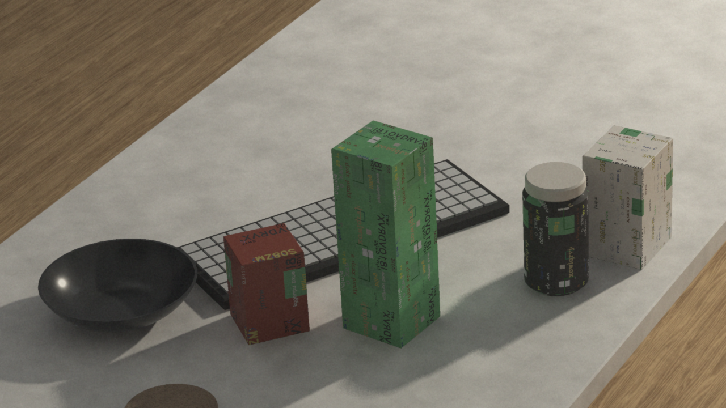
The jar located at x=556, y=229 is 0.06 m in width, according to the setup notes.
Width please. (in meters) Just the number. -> 0.06
